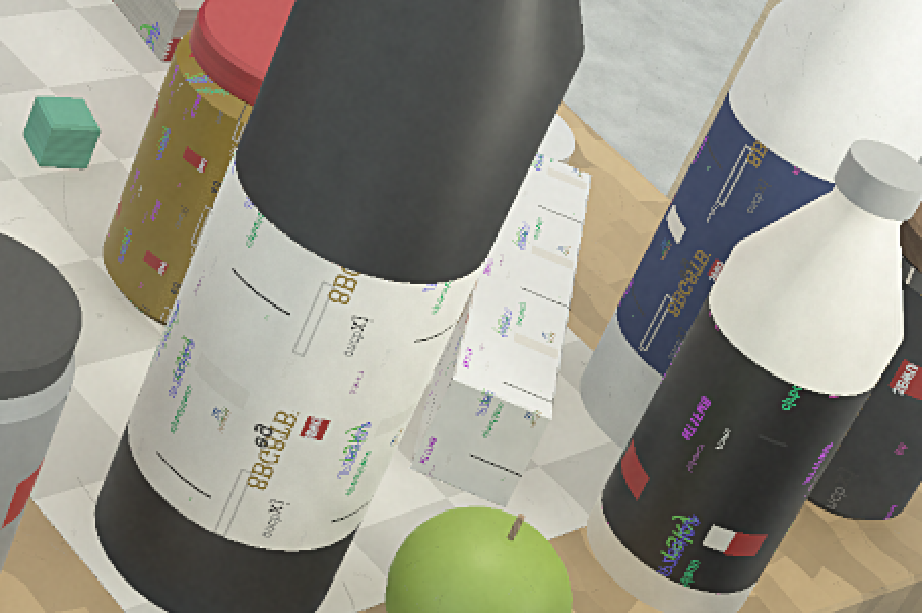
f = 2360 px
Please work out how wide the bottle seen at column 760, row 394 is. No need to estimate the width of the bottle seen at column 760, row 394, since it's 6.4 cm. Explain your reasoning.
Real span = 6.4 cm (given)
No estimate is needed, so the answer is 6.4 cm.
